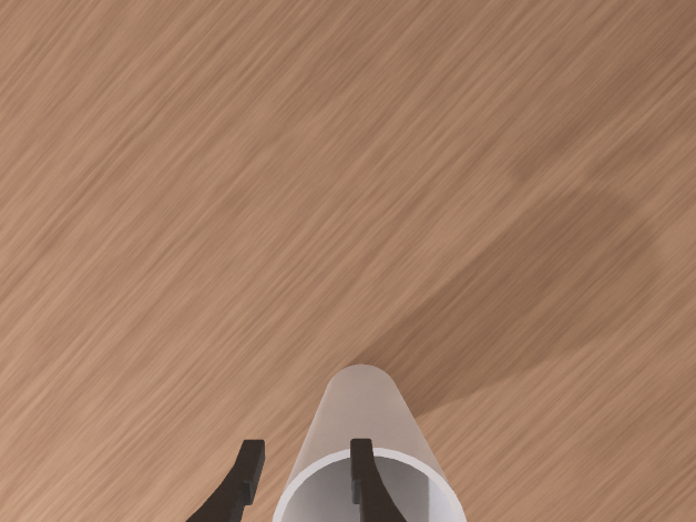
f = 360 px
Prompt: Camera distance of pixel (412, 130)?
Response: The camera is 219 millimetres from pixel (412, 130).

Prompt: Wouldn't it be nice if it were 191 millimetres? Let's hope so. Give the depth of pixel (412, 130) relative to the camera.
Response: The camera is 219 millimetres from pixel (412, 130).

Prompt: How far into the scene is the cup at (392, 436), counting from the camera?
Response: 135 millimetres from the camera.

